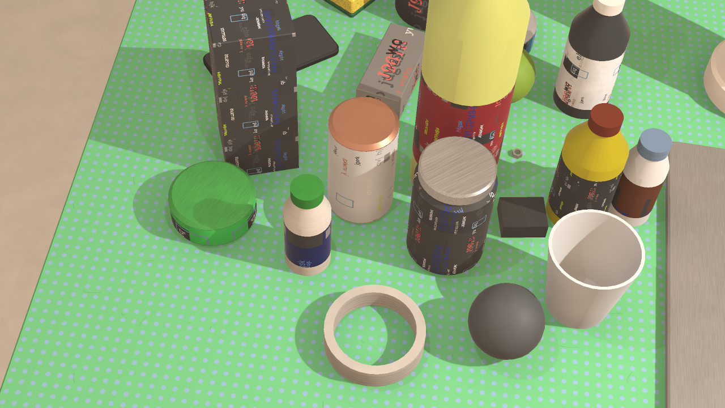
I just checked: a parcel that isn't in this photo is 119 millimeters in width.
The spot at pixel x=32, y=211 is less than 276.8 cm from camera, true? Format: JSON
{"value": true}

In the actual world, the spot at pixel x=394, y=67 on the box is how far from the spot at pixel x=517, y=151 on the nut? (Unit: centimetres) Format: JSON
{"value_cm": 16}

